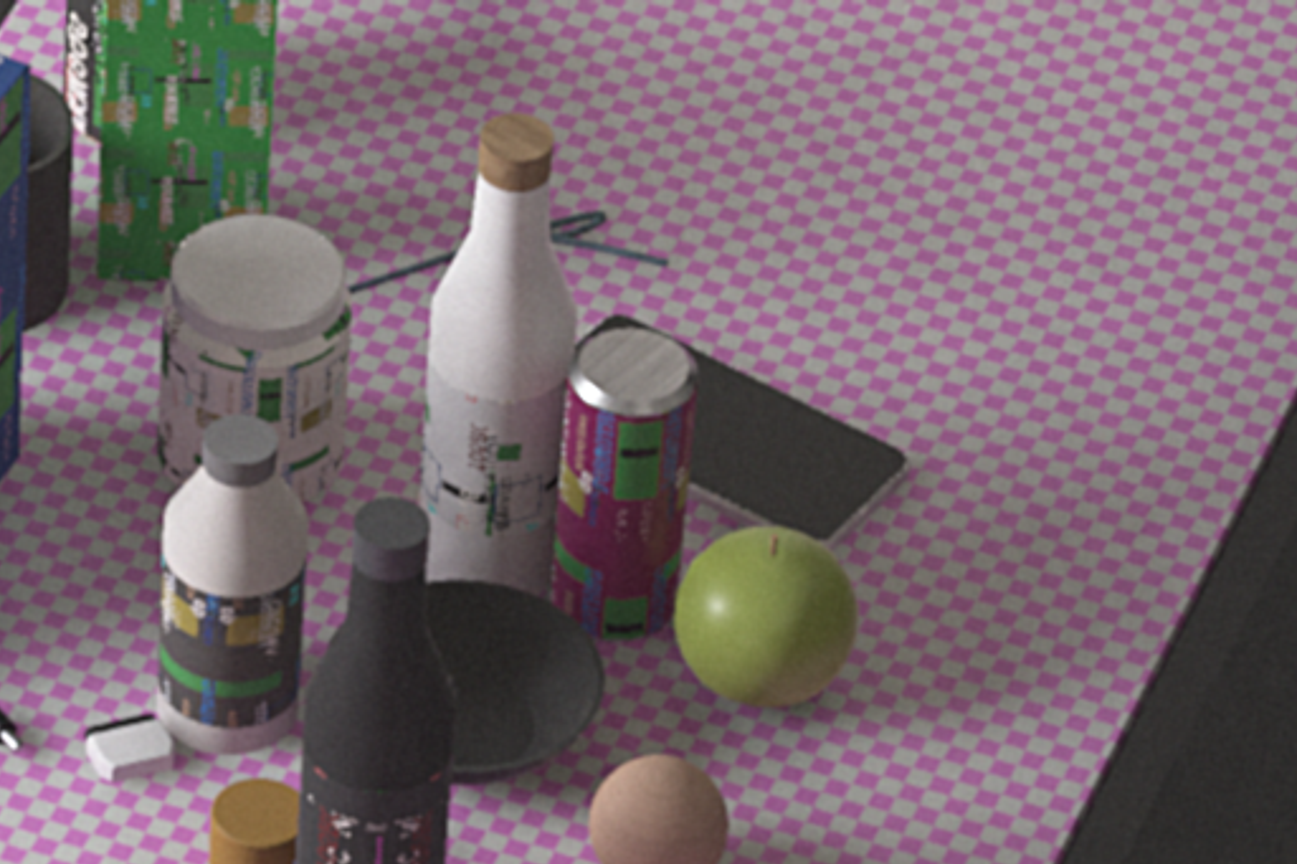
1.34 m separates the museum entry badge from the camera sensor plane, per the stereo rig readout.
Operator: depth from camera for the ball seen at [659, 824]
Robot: roughly 4.25 m
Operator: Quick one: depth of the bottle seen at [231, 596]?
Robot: roughly 4.28 m
